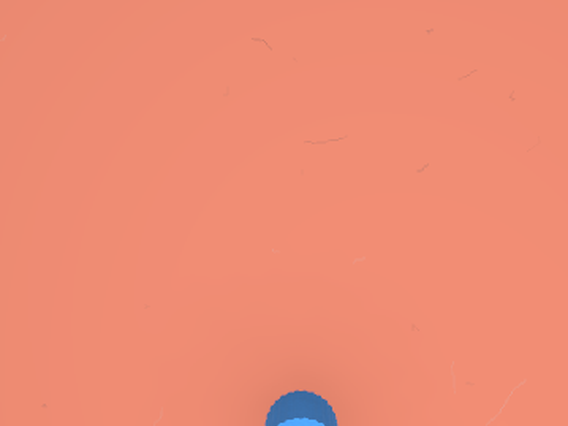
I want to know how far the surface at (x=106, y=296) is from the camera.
~22 cm
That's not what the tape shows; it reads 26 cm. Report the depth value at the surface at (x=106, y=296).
26 cm
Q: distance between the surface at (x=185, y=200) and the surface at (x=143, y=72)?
~4 cm
